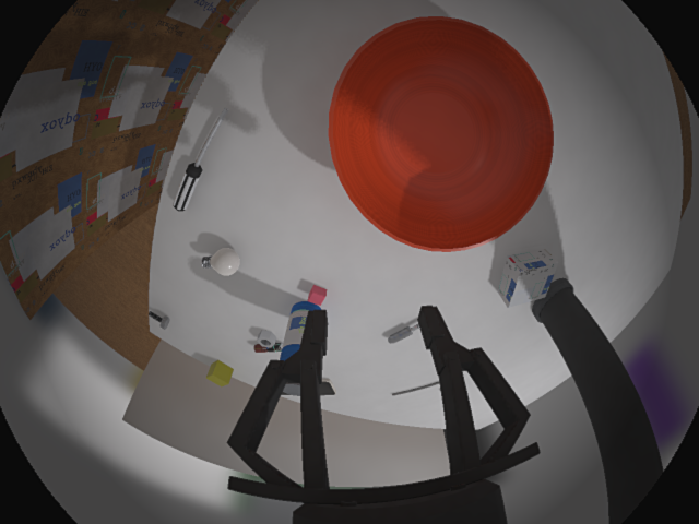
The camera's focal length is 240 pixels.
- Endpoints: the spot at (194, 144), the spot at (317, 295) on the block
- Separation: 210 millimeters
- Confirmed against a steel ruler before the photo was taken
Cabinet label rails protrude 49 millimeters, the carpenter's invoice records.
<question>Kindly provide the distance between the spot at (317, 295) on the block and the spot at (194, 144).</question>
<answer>210 millimeters</answer>
